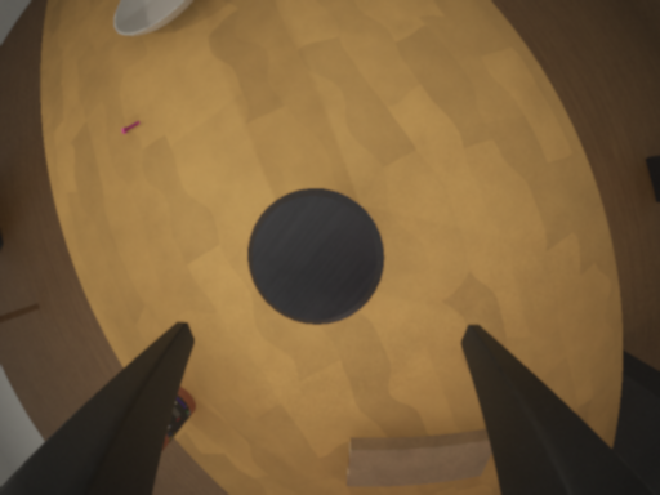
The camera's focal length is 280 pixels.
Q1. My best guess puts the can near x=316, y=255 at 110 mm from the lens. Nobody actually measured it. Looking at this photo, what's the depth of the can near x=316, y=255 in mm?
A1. 128 mm

